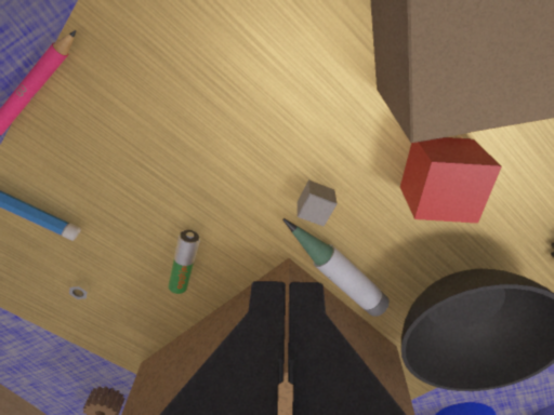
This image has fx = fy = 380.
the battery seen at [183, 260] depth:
25.6 cm
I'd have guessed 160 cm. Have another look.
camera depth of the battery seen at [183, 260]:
25.6 cm
